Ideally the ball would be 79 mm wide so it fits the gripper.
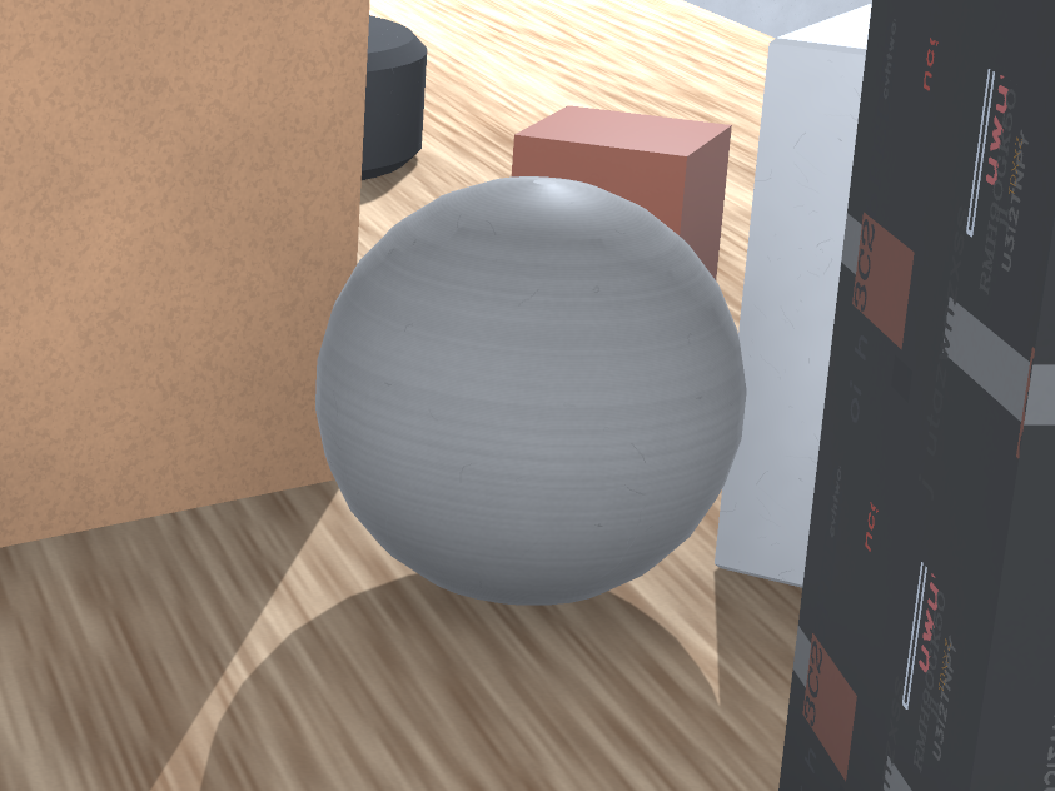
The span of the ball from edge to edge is 64 mm.
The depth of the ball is 341 mm.
